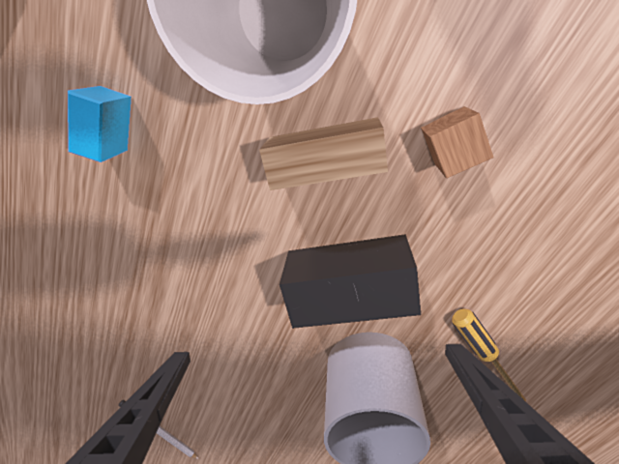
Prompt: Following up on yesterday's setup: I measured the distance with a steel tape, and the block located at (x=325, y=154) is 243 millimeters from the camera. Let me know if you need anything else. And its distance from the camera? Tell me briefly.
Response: Depth: 243 millimeters.

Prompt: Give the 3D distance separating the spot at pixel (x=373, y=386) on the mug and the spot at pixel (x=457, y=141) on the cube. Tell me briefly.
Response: I get 211 millimeters.

